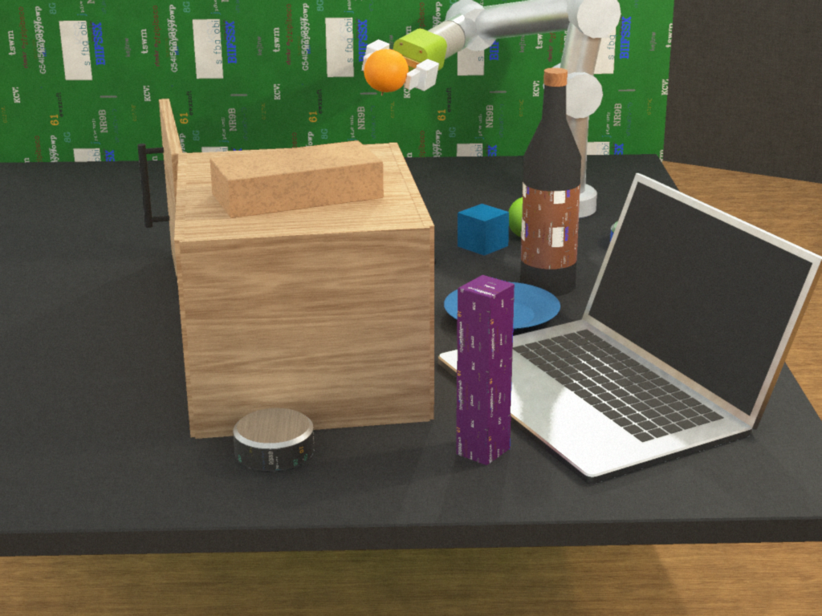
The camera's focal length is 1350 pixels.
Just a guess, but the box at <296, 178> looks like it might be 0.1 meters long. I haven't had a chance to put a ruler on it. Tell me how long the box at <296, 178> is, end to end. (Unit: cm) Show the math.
Depth: about 149.0 cm
Edge pixels: (212, 189), (382, 168)
Size in the image = sqrt((382 - 212)^2 + (189 - 168)^2) = 171 px
True size = depth * size in the image / focal length = 149.0 * 171 / 1350 = 18.9 cm
